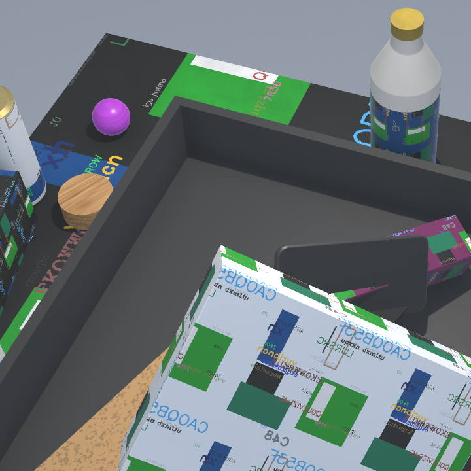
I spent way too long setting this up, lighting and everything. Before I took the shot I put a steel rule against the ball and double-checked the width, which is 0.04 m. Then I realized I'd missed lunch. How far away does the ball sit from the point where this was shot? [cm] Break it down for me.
Physical span = 4.0 cm (as stated)
Edge pixels: (92, 117), (129, 117)
Apparent span = 129 - 92 = 37 px
Focal length ≈ 1080 px
Depth = focal length · physical span / apparent span = 1080 · 4.0 / 37 = 116.8 cm
